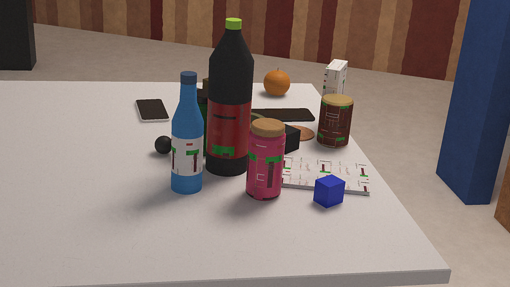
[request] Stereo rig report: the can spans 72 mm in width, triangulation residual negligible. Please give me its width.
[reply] According to the information above, 72 mm.
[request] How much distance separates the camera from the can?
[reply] It's 1371 mm away.
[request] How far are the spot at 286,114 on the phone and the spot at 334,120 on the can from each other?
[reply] It comes to 211 mm.
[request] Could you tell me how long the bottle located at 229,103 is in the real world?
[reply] It's 313 mm long.
